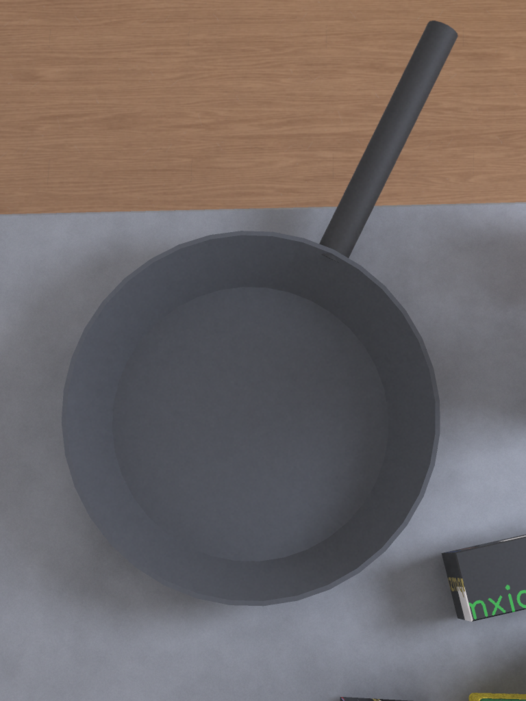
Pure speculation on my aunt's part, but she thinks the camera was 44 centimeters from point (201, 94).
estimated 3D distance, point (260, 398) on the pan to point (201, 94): 117 centimeters
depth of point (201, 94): 177 centimeters
